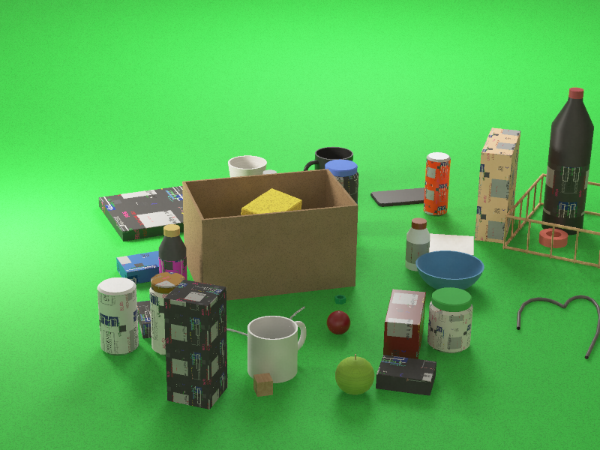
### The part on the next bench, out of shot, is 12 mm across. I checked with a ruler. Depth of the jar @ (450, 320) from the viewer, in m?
Close to 2.1 meters.

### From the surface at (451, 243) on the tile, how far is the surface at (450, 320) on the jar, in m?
roughly 0.48 meters

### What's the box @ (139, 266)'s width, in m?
It's about 0.08 meters across.

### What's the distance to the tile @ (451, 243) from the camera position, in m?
Roughly 2.55 meters from the viewpoint.

